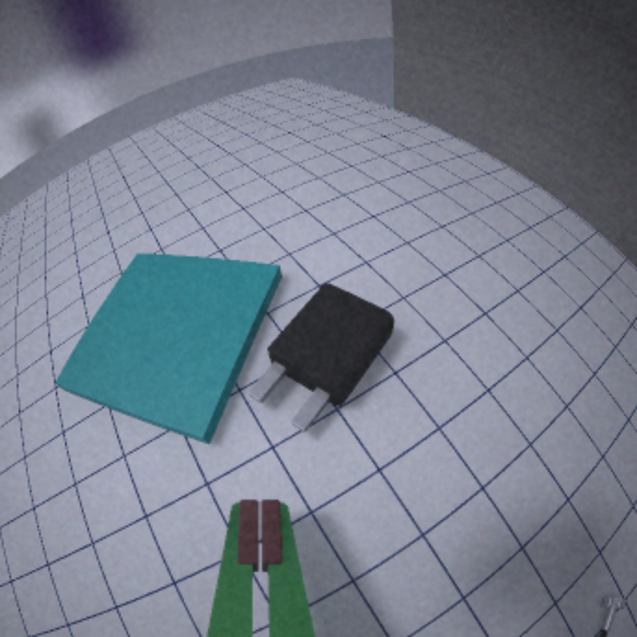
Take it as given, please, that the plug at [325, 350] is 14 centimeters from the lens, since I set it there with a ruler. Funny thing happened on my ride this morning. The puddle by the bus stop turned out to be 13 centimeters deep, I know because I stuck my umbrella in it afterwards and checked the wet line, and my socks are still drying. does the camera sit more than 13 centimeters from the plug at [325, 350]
Yes.

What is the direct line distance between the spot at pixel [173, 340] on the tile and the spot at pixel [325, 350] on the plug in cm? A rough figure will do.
7 centimeters.

